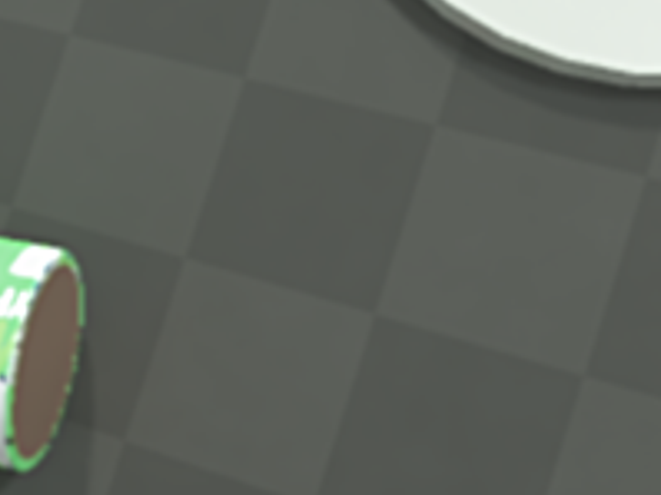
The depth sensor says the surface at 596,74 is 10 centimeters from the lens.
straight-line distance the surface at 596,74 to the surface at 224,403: 4.5 centimeters
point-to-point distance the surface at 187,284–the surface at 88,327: 1.1 centimeters
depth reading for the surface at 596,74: 10 centimeters
